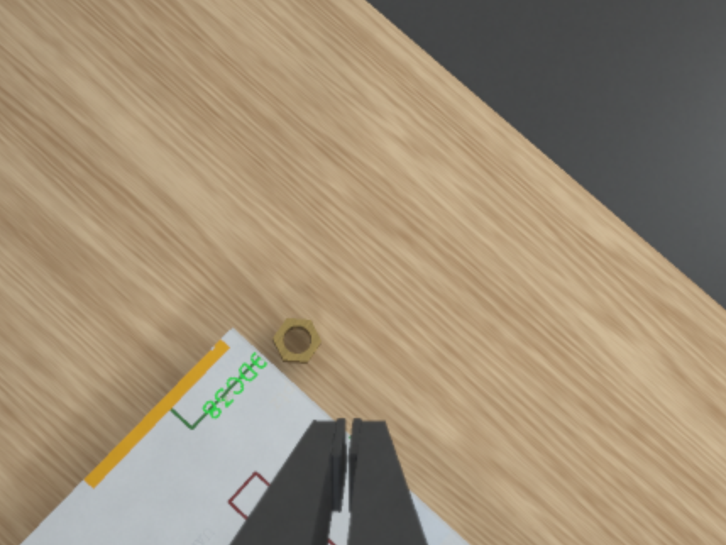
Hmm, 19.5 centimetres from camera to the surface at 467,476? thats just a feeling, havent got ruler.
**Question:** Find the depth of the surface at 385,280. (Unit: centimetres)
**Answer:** 24.4

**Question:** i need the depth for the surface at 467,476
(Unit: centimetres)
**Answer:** 23.2

